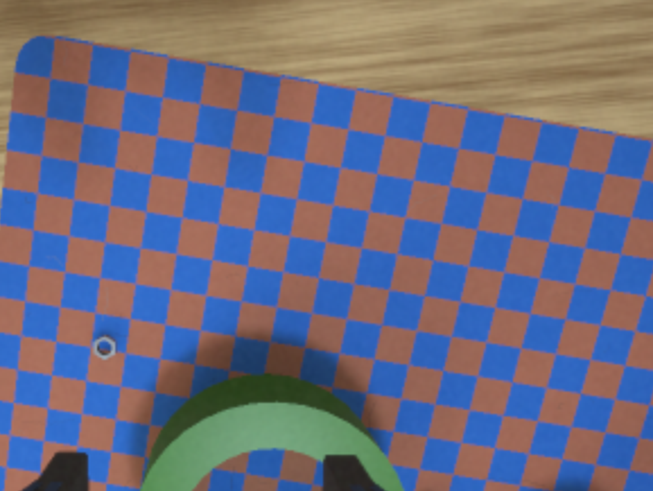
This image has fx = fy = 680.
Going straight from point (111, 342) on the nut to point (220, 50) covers 13.5 centimeters.
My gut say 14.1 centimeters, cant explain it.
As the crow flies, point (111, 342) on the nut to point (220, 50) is 13.5 centimeters.
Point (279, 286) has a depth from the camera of 30.8 centimeters.
